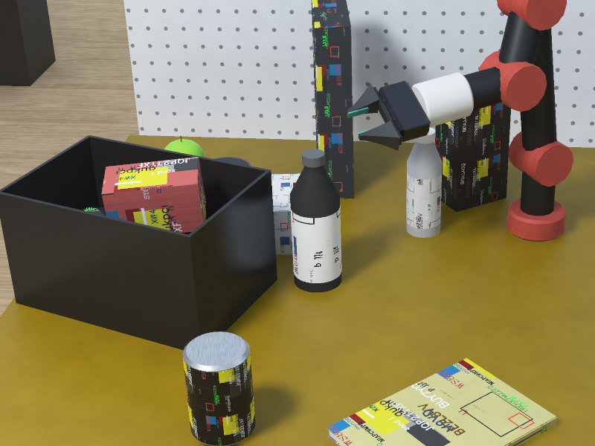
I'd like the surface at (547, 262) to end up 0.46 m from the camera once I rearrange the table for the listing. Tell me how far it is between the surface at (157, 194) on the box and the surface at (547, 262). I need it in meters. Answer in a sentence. A string stretched from the surface at (157, 194) on the box to the surface at (547, 262) would measure 0.56 m.
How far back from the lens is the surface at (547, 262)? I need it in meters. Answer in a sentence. The surface at (547, 262) sits 1.57 m from the camera.
